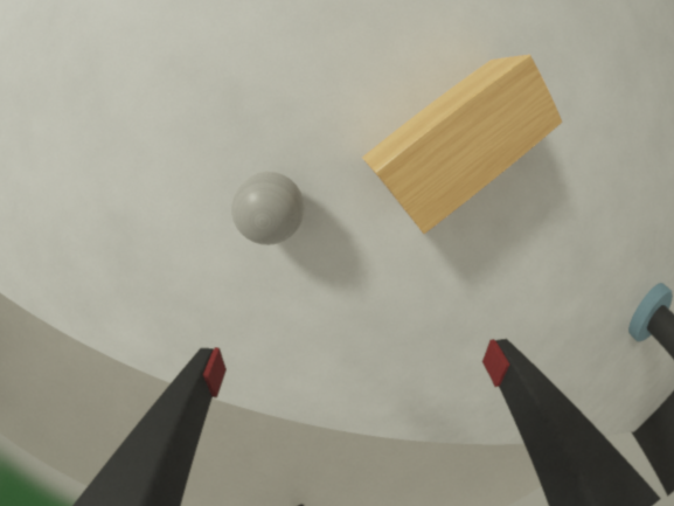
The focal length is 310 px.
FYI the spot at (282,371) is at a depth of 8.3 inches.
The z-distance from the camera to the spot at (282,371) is 8.3 inches.
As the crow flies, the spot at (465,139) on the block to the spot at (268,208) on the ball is 3.3 inches.
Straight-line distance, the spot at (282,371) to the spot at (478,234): 6.4 inches.
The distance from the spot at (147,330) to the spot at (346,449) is 53.2 inches.
